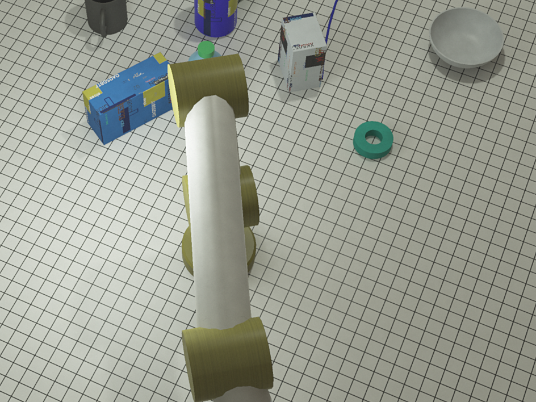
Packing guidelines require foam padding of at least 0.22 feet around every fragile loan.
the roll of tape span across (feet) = 0.2
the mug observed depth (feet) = 6.4
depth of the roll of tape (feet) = 6.1
